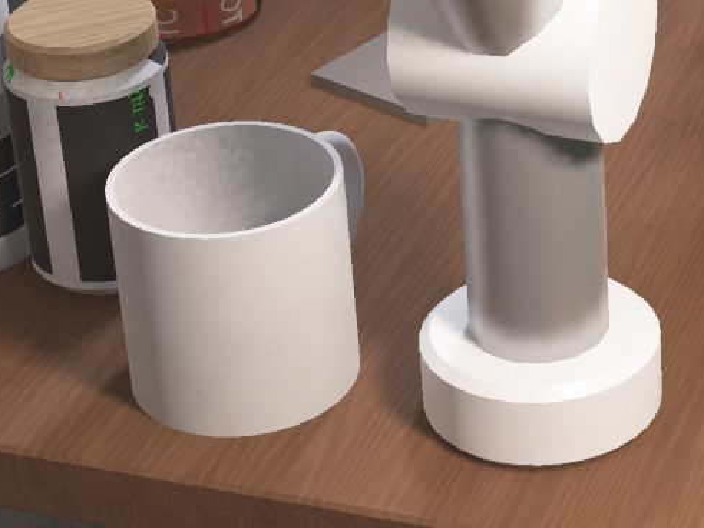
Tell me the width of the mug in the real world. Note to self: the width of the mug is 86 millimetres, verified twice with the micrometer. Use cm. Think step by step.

True size = 8.6 cm, as given
There's nothing to calculate: the width is 8.6 cm.
